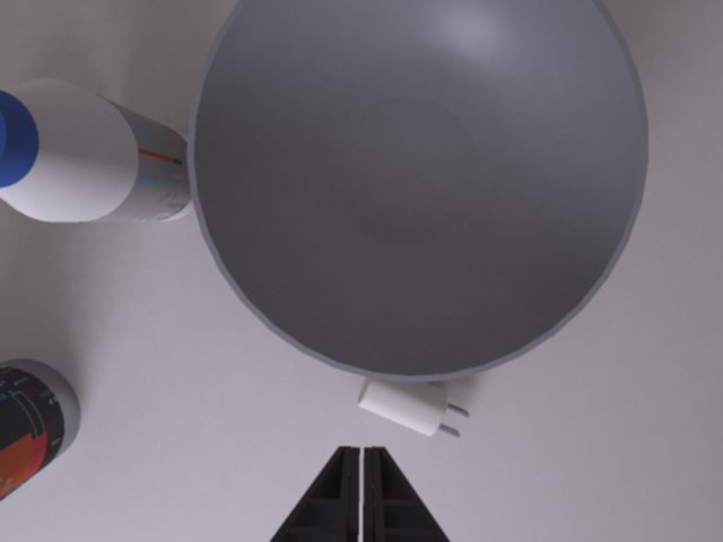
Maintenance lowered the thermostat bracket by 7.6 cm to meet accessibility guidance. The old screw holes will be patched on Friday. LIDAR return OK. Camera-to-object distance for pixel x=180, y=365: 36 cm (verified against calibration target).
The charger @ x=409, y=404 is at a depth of 33 cm.
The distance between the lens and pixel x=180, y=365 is 36 cm.
